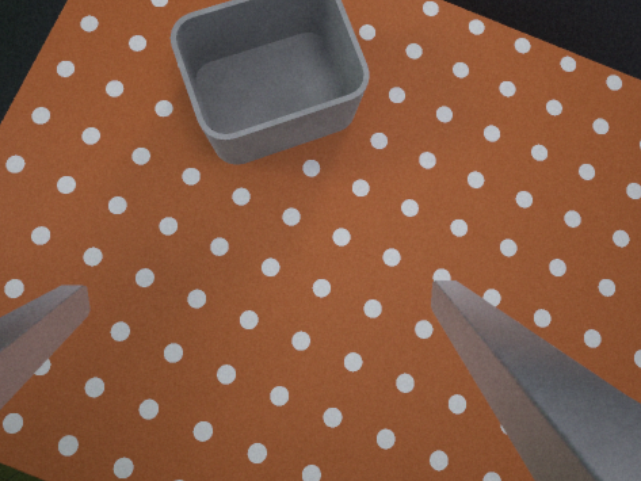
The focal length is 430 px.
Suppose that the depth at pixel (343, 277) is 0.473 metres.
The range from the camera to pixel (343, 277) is 0.473 metres.
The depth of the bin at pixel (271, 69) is 0.482 metres.
